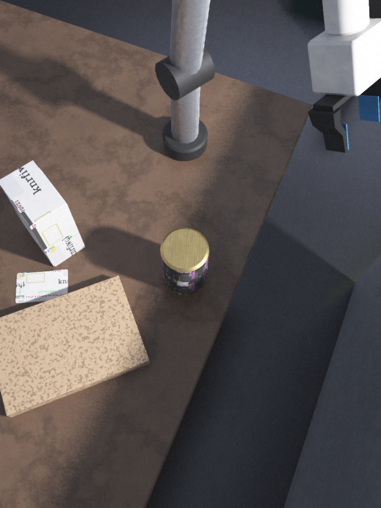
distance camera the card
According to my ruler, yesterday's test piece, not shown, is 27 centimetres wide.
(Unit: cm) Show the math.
True size ≈ 5.2 cm
Edge pixels: (40, 271), (42, 300)
Size in the image = √((42 − 40)² + (300 − 271)²) = 29 px
Focal length ≈ 520 px
Depth = focal length × true size ÷ size in the image = 520 × 5.2 ÷ 29 = 93.2 cm
